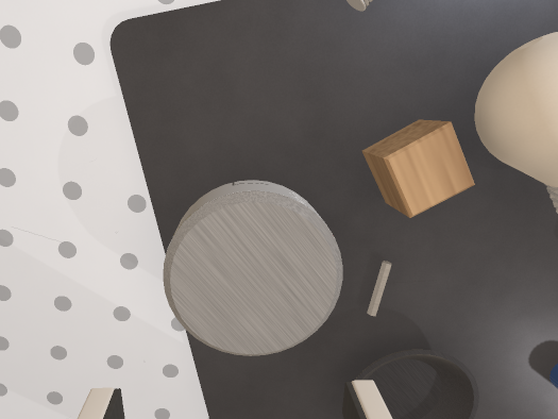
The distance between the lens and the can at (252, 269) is 17 cm.
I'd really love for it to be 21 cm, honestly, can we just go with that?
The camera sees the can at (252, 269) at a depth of 17 cm.
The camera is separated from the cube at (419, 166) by 17 cm.
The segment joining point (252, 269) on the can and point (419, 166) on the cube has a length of 9 cm.
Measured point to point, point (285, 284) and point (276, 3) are 13 cm apart.
